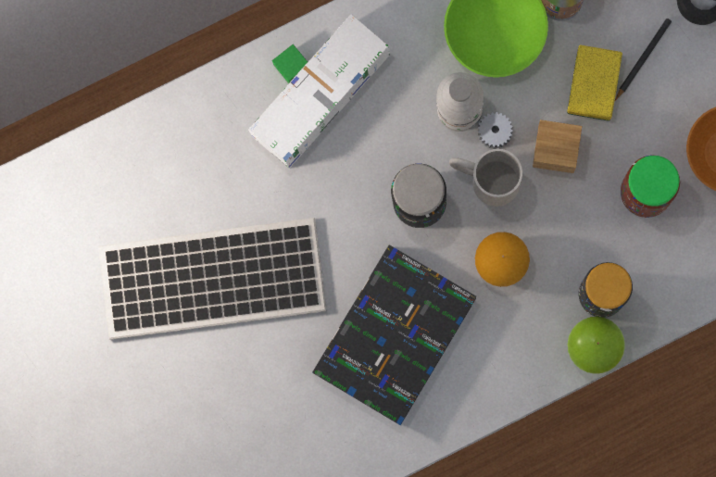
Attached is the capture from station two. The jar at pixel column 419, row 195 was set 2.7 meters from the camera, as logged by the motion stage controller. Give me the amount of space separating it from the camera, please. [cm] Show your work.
Distance ≈ 270.0 cm (from the question)
No estimate is needed, so the answer is 270.0 cm.
